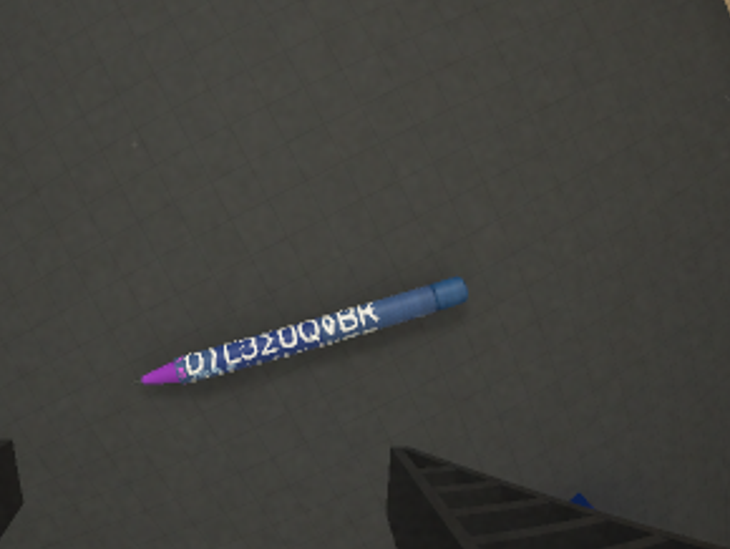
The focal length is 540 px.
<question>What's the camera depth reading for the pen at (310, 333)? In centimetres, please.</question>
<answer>19 cm.</answer>
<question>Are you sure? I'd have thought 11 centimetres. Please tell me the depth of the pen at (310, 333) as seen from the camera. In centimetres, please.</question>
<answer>Somewhere near 19 cm.</answer>
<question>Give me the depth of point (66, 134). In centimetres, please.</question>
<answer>Looks like 17.2 cm.</answer>
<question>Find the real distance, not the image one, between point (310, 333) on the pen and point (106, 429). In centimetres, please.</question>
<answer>Somewhere around 9.3 cm.</answer>
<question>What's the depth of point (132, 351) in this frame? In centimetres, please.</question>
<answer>Its depth is about 18.9 cm.</answer>
